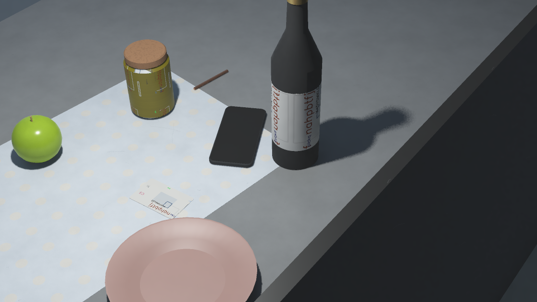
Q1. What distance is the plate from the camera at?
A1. 105.4 centimeters

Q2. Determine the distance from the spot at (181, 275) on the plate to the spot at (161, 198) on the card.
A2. 16.4 centimeters

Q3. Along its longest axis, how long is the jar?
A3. 13.2 centimeters

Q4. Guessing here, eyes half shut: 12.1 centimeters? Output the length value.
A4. 13.2 centimeters

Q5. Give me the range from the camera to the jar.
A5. 125.9 centimeters

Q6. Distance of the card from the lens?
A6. 117.3 centimeters

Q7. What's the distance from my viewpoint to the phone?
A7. 126.9 centimeters

